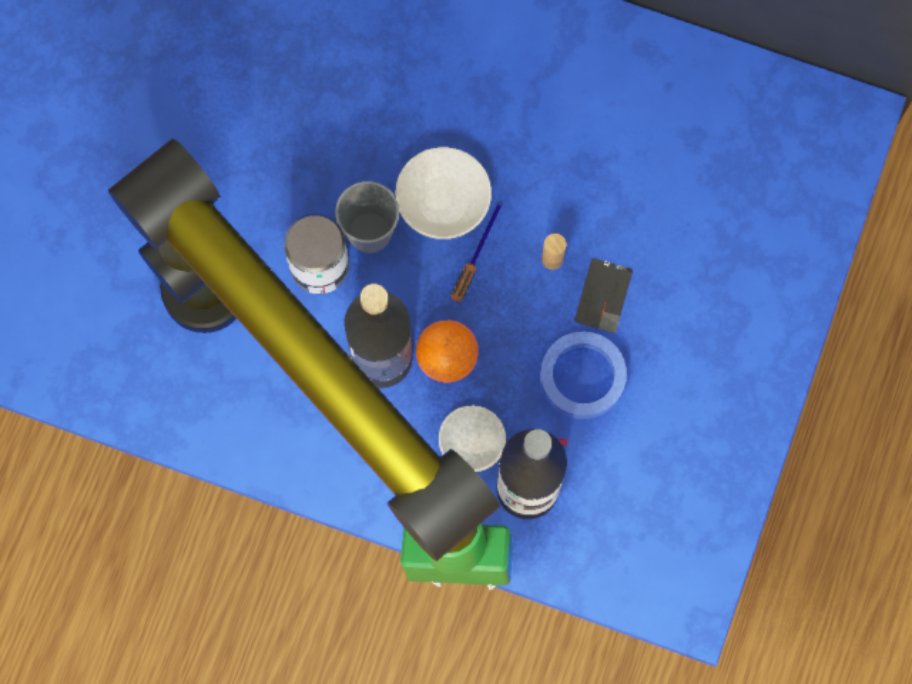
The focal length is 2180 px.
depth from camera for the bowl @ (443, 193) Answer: Around 274 cm.
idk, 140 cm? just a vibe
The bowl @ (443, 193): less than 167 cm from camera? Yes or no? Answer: No.
